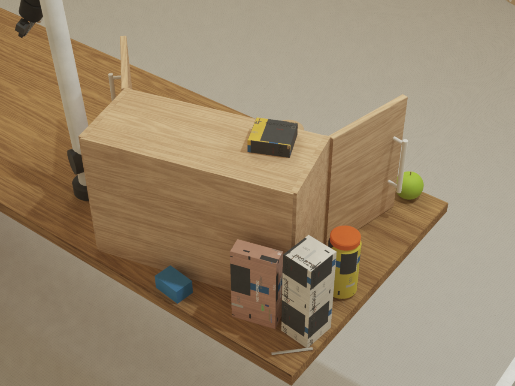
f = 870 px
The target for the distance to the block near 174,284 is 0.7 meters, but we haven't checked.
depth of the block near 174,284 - 1.7 meters
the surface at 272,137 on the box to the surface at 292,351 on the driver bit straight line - 0.4 meters
